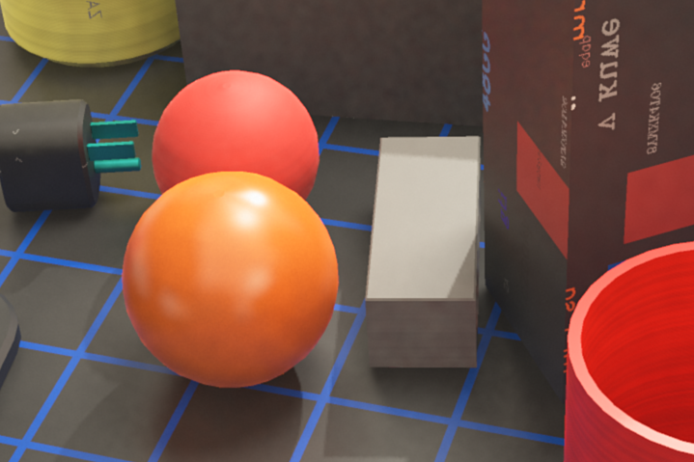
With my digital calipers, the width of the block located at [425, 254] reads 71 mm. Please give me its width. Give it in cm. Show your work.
True size = 7.1 cm (as stated)
There's nothing to calculate: the width is 7.1 cm.
